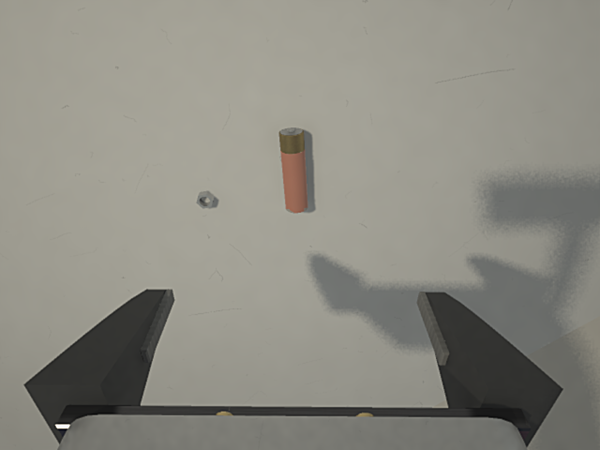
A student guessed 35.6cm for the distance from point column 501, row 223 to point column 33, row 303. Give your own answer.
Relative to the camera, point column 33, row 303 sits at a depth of 29.5cm.
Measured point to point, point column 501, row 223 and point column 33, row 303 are 34.8cm apart.
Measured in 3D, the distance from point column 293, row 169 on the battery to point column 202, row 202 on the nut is 6.7cm.
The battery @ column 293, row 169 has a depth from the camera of 22.2cm.
